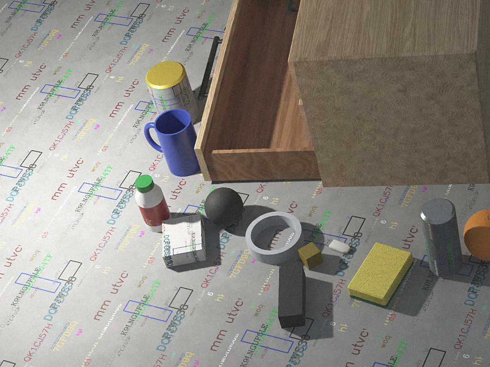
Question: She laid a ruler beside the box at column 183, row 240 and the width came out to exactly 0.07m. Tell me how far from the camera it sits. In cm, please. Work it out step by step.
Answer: Real span = 7.0 cm, as given
Endpoints: (162, 244), (204, 236)
Span in pixels = sqrt((204 - 162)**2 + (244 - 236)**2) = 43 px
Focal length ~ 1340 px
Depth = focal length * real span / span in pixels = 1340 * 7.0 / 43 = 218.1 cm
